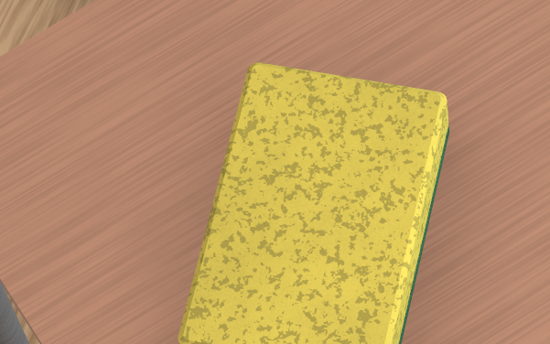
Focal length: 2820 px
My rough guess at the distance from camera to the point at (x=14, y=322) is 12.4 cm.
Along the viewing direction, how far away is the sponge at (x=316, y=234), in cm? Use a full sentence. The camera is separated from the sponge at (x=316, y=234) by 96.1 cm.
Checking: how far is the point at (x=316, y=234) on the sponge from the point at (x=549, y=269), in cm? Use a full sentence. The segment joining the point at (x=316, y=234) on the sponge and the point at (x=549, y=269) has a length of 8.4 cm.
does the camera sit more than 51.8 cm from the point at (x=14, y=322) yes
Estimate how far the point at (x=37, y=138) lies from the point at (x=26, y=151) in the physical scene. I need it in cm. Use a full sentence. The distance from the point at (x=26, y=151) to the point at (x=37, y=138) is 0.6 cm.
